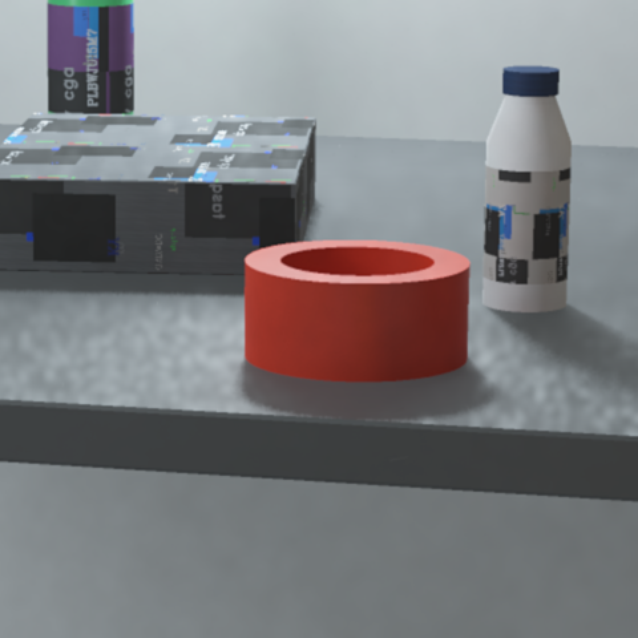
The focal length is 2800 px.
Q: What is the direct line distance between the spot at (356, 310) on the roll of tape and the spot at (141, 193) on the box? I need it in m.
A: 0.3 m
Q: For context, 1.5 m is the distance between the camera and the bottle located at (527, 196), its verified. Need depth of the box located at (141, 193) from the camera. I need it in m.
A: 1.6 m
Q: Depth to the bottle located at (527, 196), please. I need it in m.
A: 1.5 m
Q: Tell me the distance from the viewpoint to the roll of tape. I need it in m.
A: 1.3 m
